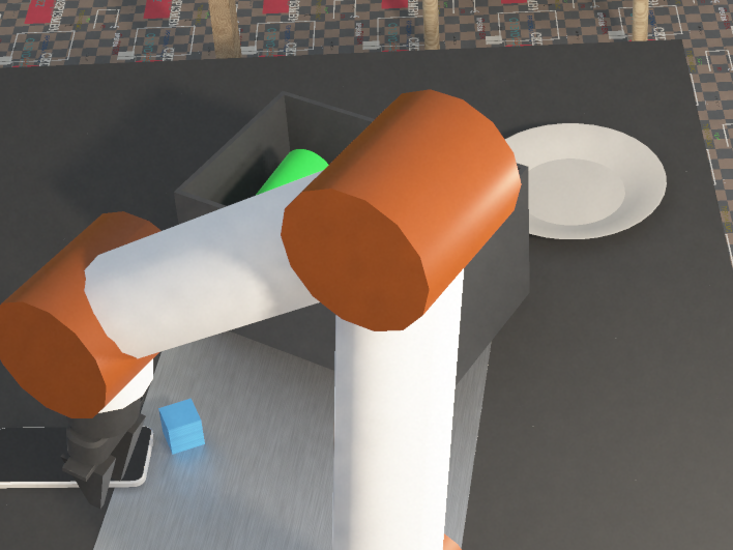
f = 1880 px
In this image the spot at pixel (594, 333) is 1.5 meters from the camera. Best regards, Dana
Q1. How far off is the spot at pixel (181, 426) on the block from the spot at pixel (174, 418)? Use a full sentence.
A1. A straight line from the spot at pixel (181, 426) on the block to the spot at pixel (174, 418) would be 0.01 meters long.

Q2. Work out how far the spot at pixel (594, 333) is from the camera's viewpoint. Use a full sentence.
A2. The spot at pixel (594, 333) is at a depth of 1.5 meters.

